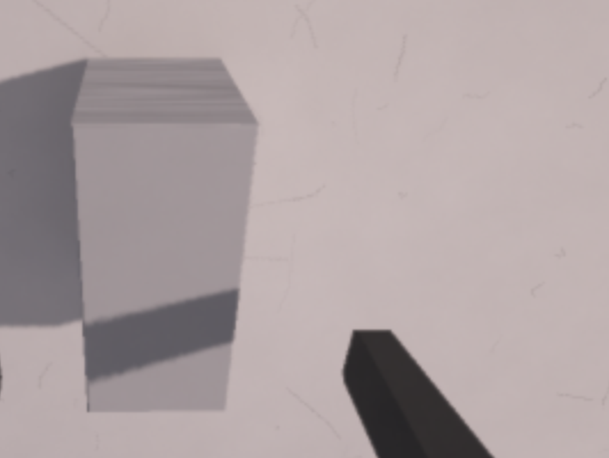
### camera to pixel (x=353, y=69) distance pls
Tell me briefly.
About 6.9 inches from the camera.

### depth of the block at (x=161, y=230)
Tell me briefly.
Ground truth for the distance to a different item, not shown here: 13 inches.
Estimated at 4.8 inches.

